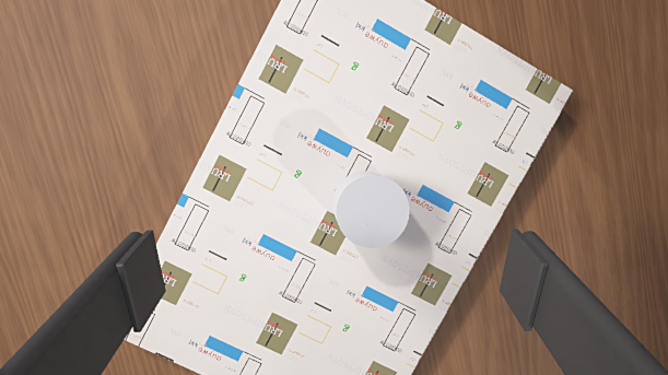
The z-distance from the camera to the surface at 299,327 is 22 cm.
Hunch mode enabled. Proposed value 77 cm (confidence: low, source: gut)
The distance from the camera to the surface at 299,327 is 22 cm.
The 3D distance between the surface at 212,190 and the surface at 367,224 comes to 8 cm.
